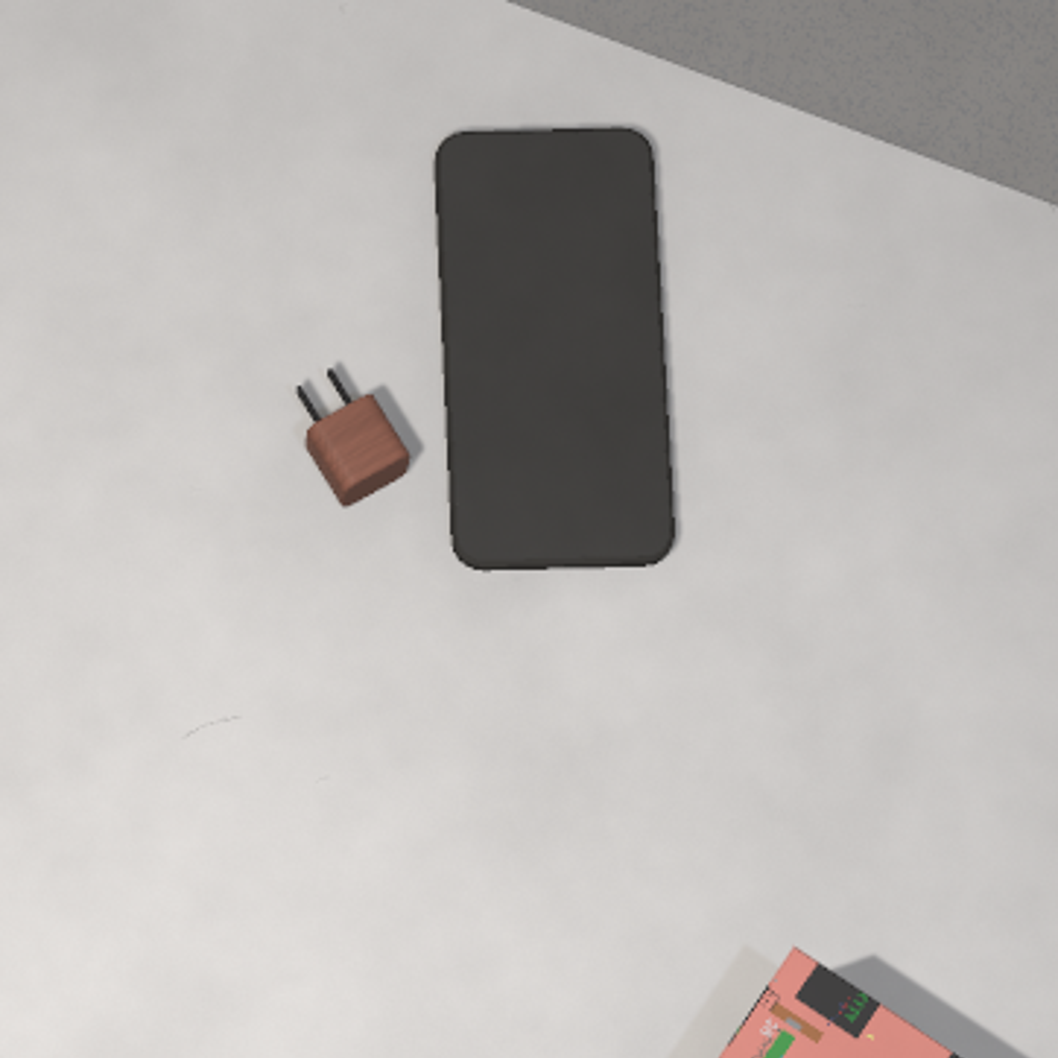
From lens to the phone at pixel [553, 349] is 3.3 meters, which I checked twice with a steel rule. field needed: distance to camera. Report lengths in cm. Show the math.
Distance ~ 330.0 cm, as given
There's nothing to calculate: the depth is 330.0 cm.
